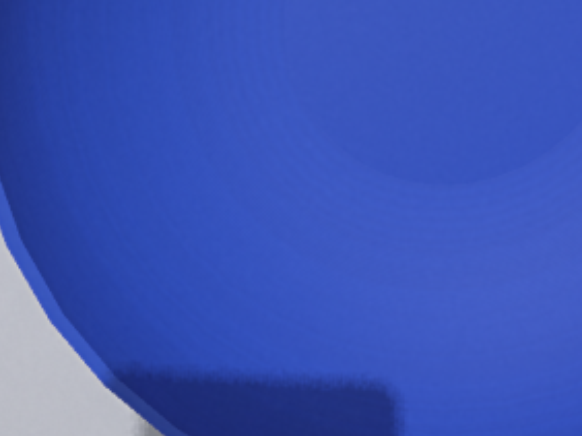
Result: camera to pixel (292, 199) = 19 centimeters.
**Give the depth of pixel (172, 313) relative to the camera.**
17.4 centimeters

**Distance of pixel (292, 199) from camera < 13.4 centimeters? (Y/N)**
N

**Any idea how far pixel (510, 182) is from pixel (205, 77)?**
6.5 centimeters

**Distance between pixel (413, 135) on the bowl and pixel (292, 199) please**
2.7 centimeters

